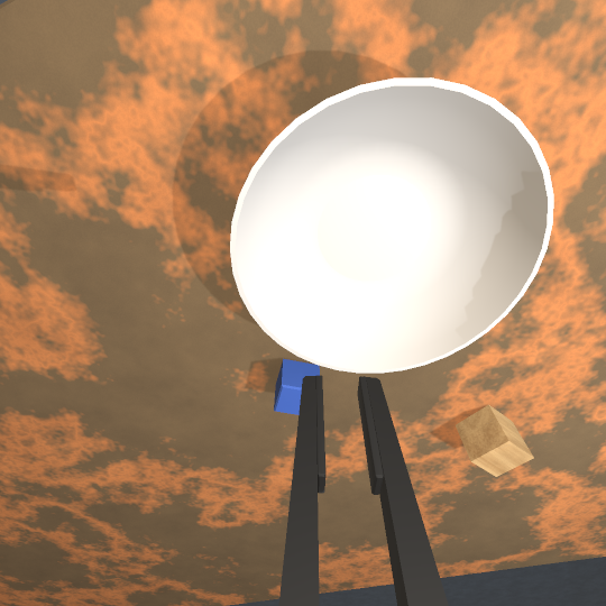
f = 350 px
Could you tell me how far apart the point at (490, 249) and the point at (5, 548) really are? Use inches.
29 inches

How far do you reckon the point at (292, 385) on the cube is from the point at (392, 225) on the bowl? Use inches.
6 inches

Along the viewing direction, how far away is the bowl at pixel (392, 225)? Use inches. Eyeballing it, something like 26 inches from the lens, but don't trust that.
9 inches

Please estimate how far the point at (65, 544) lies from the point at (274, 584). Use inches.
13 inches

